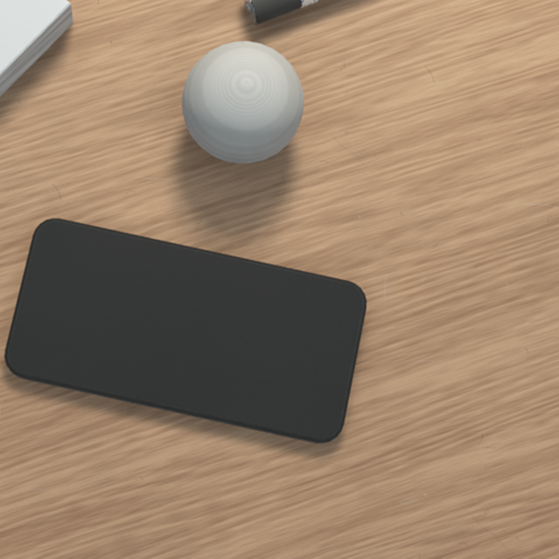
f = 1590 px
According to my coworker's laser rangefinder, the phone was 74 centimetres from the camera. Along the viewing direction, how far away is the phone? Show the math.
Depth: about 74.0 cm (as stated)
No estimate is needed, so the answer is 74.0 cm.
